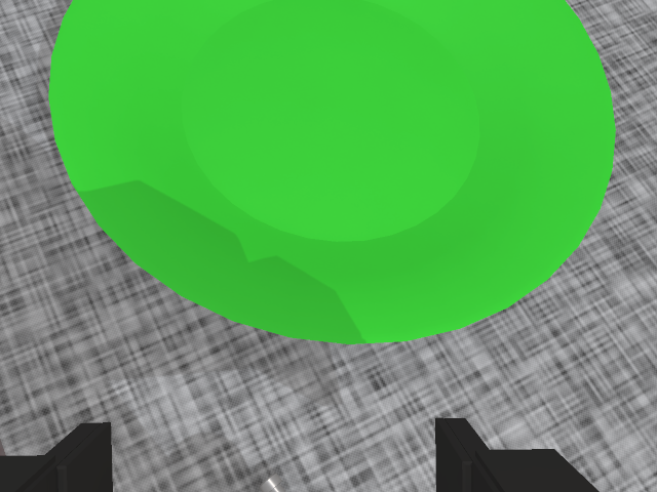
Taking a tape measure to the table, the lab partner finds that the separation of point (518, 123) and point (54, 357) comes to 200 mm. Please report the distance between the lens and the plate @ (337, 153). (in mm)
289 mm.
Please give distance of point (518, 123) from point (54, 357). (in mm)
200 mm
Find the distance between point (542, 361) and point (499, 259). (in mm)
I get 41 mm.
